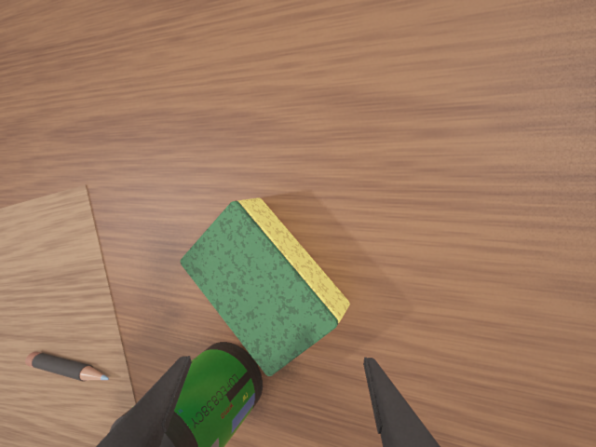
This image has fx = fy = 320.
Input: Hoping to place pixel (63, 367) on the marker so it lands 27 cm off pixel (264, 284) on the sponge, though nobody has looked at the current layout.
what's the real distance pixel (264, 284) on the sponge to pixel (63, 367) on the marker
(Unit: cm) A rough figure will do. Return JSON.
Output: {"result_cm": 31}
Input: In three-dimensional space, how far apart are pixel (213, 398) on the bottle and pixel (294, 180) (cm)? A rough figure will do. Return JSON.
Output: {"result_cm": 18}
